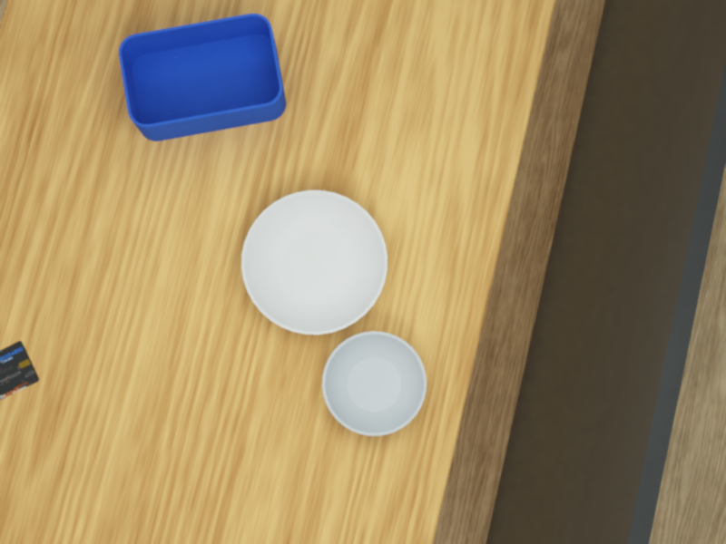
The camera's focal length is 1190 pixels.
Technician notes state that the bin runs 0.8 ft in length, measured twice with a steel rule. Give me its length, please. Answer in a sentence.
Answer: It's 0.8 ft long.
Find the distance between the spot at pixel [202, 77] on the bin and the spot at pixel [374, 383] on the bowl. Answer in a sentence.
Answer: I get 1.8 ft.
